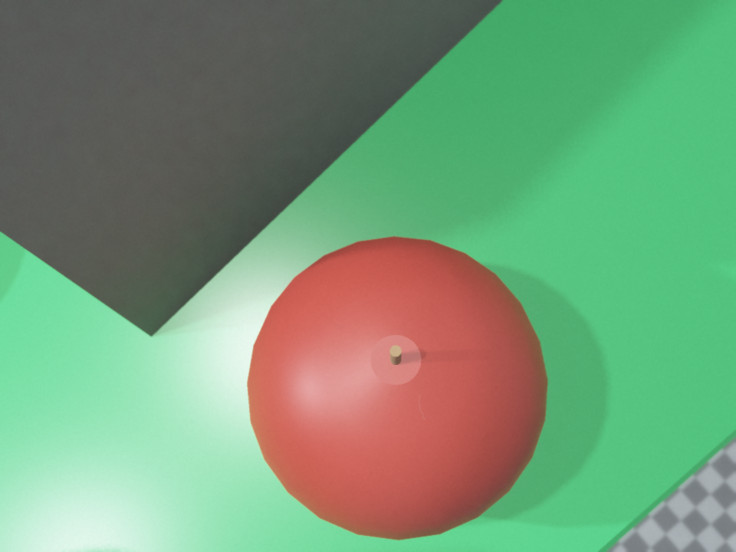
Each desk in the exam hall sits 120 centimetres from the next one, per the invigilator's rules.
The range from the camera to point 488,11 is 28.7 centimetres.
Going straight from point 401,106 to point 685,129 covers 9.9 centimetres.
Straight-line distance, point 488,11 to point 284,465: 18.3 centimetres.
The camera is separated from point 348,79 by 23.6 centimetres.
